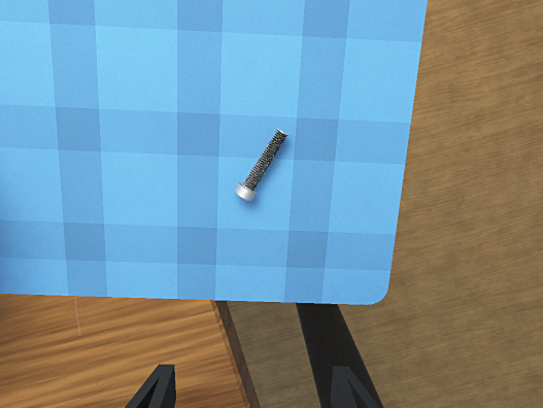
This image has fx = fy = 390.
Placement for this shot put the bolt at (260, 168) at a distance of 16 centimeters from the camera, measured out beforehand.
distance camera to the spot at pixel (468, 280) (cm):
123.5
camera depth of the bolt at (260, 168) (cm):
16
